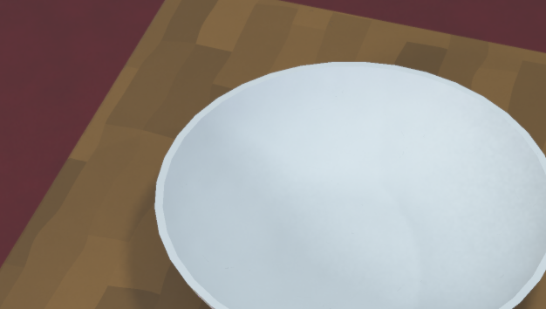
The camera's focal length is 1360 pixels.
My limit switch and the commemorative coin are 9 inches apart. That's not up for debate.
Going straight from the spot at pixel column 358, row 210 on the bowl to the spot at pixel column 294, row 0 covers 55 inches.
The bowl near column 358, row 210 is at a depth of 22 inches.
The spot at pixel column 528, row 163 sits 21 inches from the camera.
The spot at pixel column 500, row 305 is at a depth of 19 inches.
